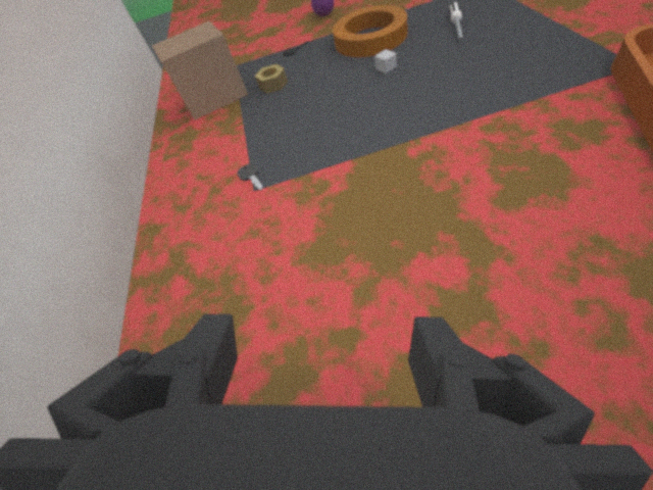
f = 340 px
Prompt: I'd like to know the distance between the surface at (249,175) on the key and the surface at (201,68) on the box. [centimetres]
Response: 18.7 cm

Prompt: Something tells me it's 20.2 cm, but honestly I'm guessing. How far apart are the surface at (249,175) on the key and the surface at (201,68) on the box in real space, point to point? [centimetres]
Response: 18.7 cm

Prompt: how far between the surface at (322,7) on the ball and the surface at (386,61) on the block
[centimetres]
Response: 24.3 cm

